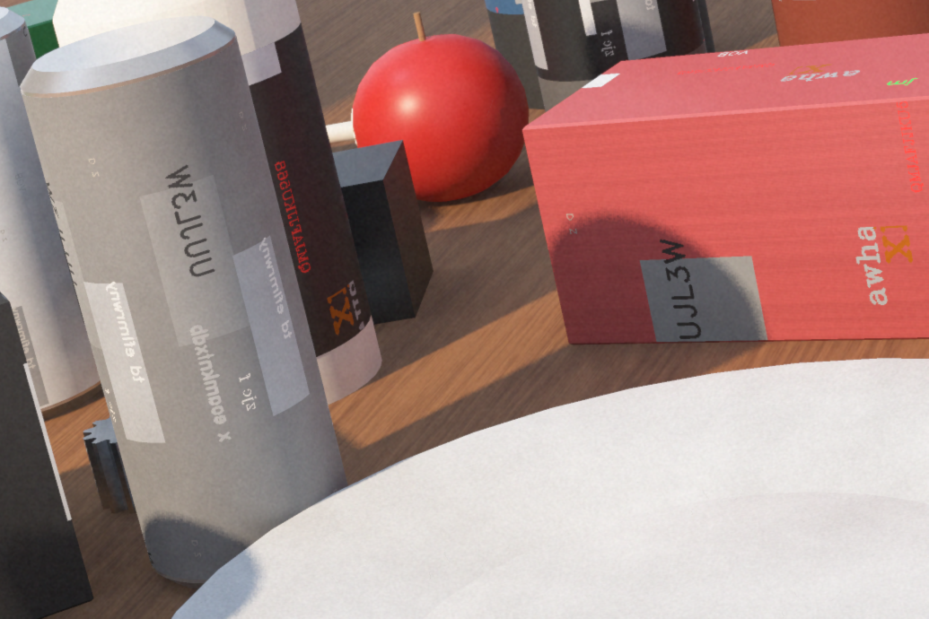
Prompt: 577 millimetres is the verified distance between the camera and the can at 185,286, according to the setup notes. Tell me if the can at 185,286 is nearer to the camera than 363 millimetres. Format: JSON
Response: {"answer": false}

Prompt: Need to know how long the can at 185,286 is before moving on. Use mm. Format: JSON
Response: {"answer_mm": 128}

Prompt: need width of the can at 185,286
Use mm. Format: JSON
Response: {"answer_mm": 52}

